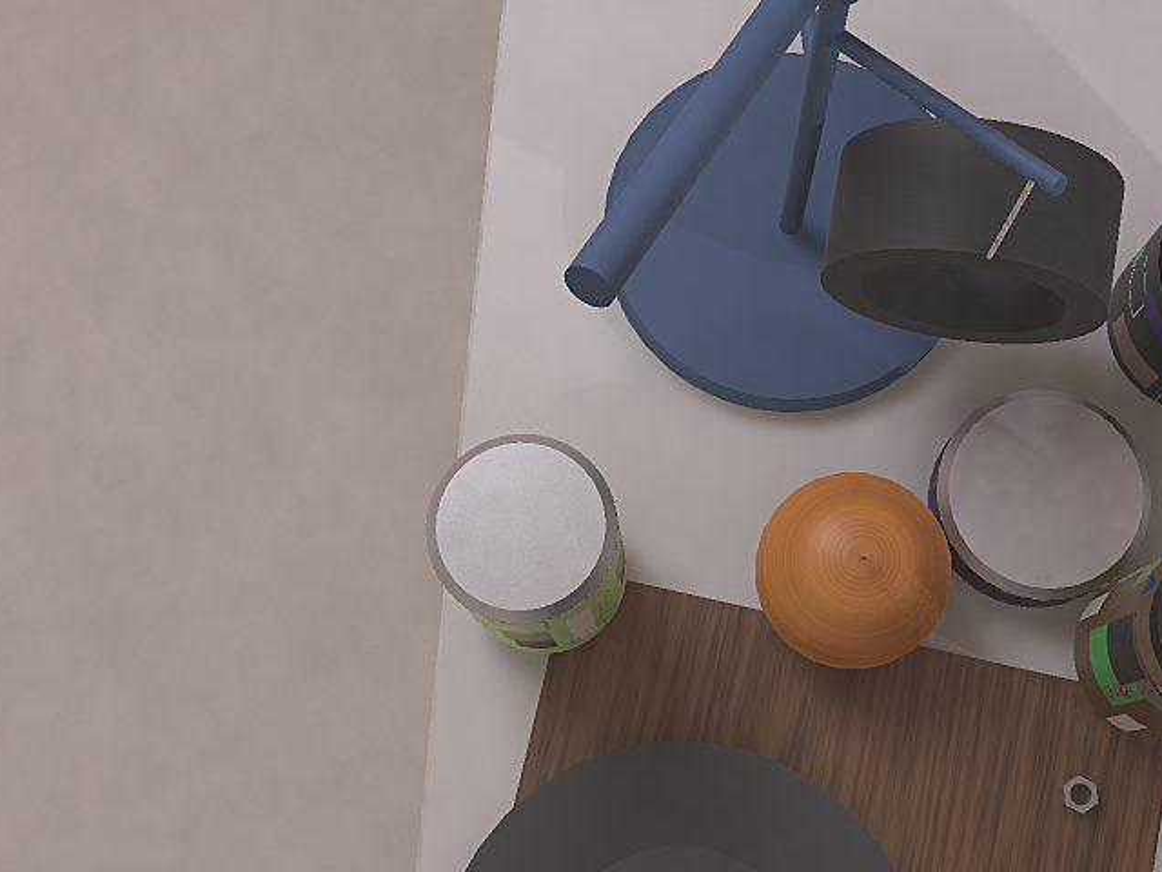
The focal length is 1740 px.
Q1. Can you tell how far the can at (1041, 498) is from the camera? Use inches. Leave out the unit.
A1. 27.1

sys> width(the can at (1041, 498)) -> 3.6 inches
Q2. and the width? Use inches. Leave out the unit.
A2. 3.6

